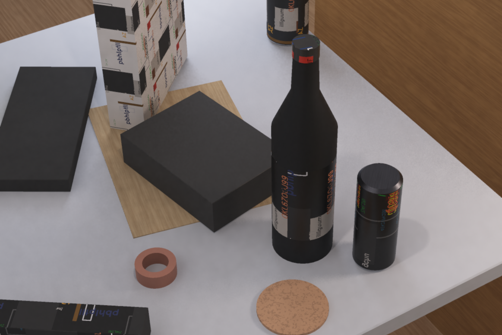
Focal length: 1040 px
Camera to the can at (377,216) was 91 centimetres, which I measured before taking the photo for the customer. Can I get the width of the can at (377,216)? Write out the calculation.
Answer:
Depth ~ 91.0 cm (your figure)
Endpoints: (355, 215), (398, 218)
Span in pixels = sqrt((398 - 355)**2 + (218 - 215)**2) = 43 px
Real span = depth * span in pixels / focal length = 91.0 * 43 / 1040 = 3.8 cm
